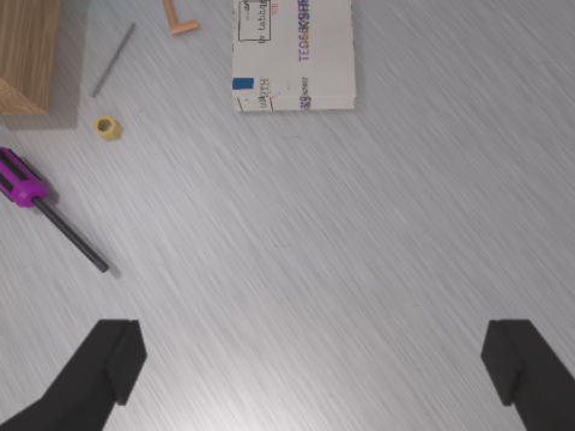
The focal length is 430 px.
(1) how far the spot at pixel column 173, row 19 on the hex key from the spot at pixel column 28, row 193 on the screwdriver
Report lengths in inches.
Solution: 7.1
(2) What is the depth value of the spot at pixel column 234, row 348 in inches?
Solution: 12.1
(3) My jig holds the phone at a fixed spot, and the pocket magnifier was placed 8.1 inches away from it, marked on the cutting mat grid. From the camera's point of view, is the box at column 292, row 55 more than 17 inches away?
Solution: no
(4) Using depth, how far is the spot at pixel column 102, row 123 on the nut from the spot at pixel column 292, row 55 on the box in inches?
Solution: 6.4
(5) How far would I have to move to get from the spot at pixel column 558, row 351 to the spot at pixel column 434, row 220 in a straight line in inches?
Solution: 5
